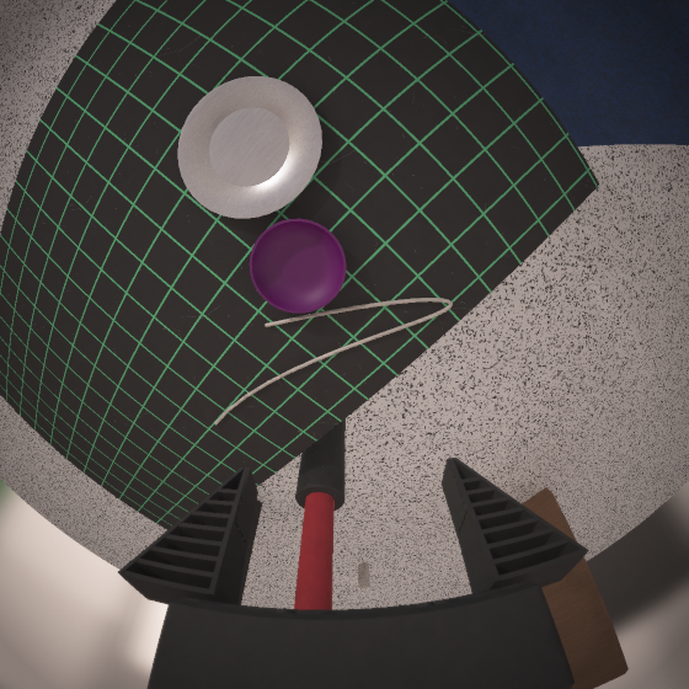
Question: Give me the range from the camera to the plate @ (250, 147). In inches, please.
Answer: 12.4

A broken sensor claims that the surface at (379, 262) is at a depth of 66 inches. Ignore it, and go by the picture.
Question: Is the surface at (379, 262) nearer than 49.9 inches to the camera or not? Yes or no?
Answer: Yes.

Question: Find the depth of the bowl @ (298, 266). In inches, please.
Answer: 14.9

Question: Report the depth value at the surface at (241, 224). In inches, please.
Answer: 14.2

